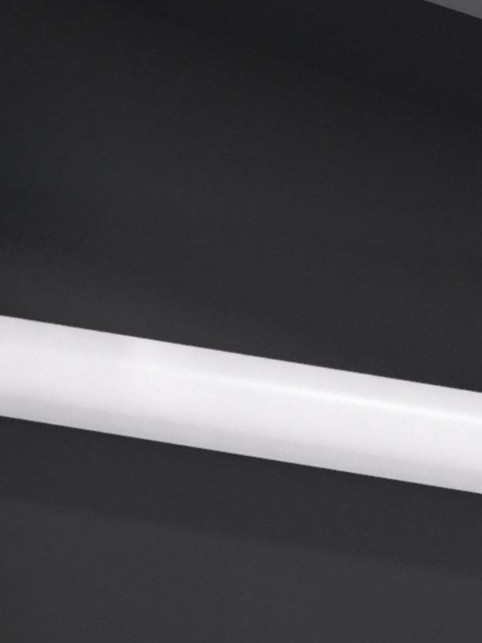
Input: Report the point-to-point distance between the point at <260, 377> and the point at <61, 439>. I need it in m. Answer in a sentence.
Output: The segment joining the point at <260, 377> and the point at <61, 439> has a length of 0.058 m.
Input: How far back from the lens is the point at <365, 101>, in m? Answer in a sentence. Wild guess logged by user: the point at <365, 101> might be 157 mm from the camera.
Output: The distance between the lens and the point at <365, 101> is 0.385 m.
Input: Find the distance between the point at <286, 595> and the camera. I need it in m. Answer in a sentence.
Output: The z-distance from the camera to the point at <286, 595> is 0.368 m.
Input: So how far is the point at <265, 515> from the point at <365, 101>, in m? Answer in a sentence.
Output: The straight-line distance between the point at <265, 515> and the point at <365, 101> is 0.113 m.
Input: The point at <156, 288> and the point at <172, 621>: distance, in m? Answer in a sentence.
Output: The straight-line distance between the point at <156, 288> and the point at <172, 621> is 0.086 m.
